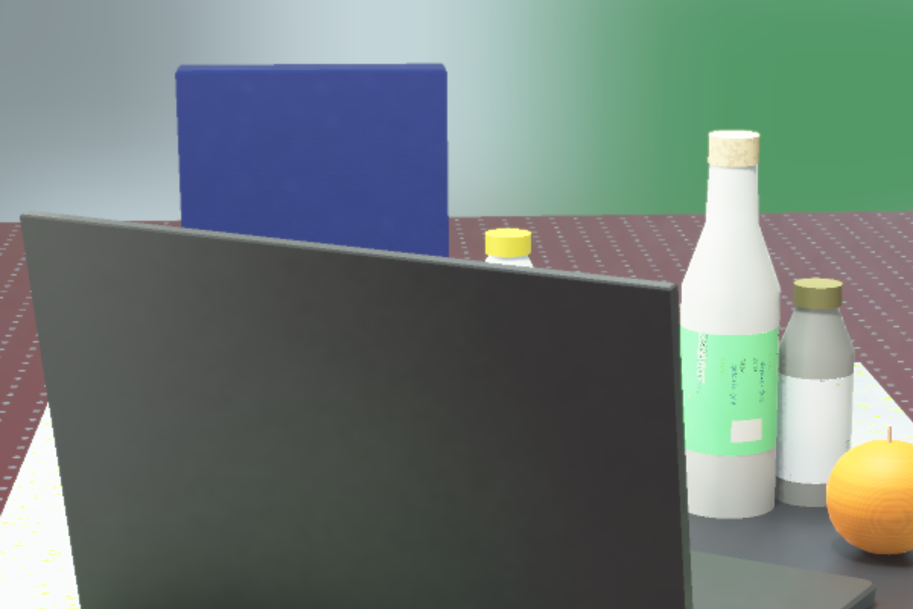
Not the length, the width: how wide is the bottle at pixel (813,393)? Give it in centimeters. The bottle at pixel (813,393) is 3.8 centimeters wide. 3.8 centimetres
